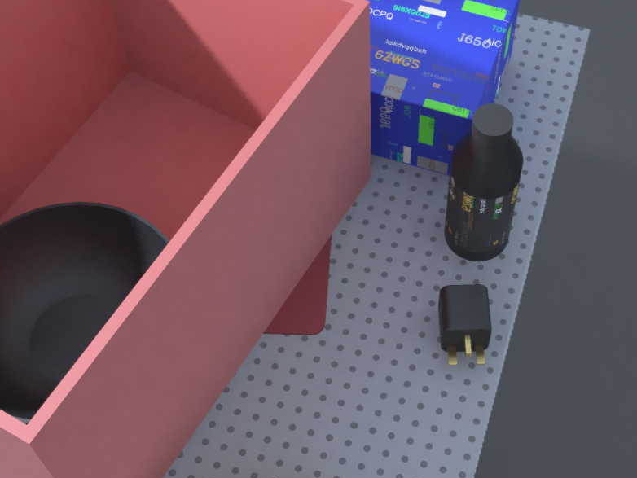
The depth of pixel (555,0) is 198.5 centimeters.
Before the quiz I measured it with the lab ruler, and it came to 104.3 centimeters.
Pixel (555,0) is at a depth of 104.3 centimeters.
